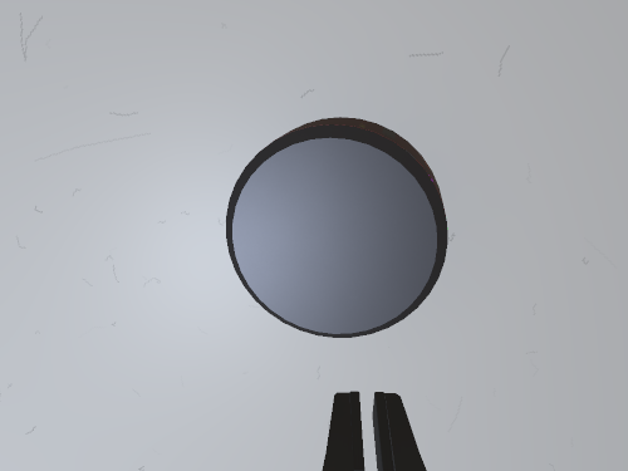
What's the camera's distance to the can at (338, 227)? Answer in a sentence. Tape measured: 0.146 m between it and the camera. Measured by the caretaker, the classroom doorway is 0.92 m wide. Seen from the camera, the can at (338, 227) lies at a depth of 0.146 m.
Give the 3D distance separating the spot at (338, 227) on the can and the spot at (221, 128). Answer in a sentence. The 3D distance between the spot at (338, 227) on the can and the spot at (221, 128) comes to 0.054 m.
